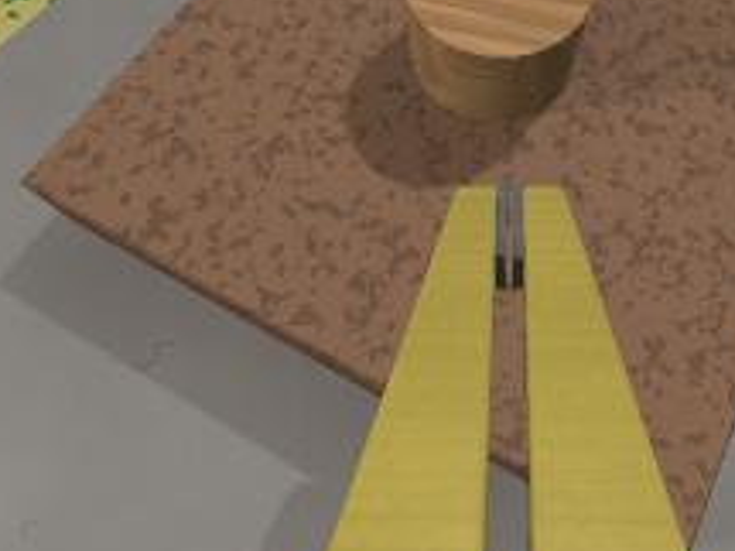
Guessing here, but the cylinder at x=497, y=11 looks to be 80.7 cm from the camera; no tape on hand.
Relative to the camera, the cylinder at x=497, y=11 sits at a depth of 12.2 cm.
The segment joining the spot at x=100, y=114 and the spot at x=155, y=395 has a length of 5.7 cm.
